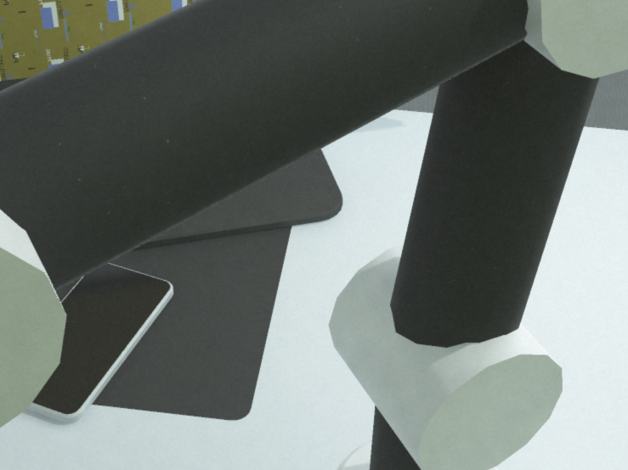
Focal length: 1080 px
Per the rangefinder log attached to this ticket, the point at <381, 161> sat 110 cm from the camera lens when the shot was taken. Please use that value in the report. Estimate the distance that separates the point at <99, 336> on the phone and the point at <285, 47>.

54 cm

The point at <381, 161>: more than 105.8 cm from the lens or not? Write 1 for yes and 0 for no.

1

